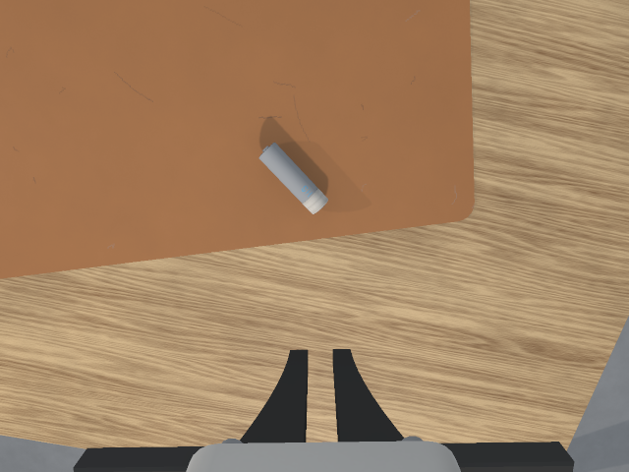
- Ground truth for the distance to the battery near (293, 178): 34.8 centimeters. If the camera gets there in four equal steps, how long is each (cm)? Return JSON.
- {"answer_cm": 8.7}
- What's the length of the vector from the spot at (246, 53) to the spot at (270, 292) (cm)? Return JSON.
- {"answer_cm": 21.9}
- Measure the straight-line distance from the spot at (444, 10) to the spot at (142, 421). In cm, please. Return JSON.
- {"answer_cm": 50.2}
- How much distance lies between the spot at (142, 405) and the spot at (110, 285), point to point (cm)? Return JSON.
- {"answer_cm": 14.2}
